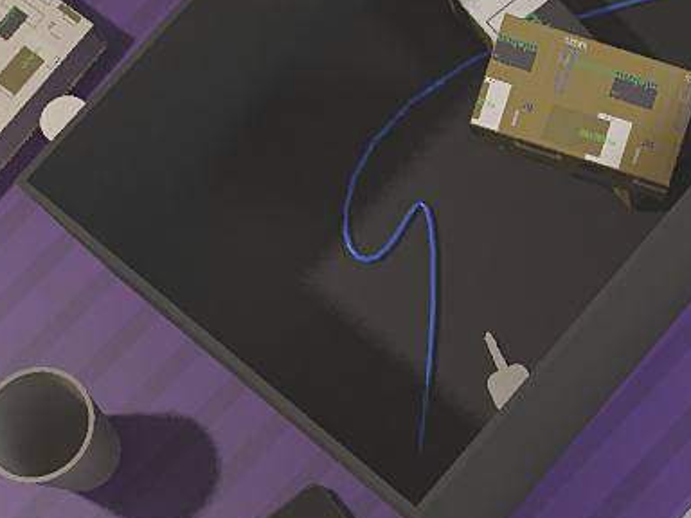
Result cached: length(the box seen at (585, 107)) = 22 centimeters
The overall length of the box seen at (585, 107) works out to 22 centimeters.
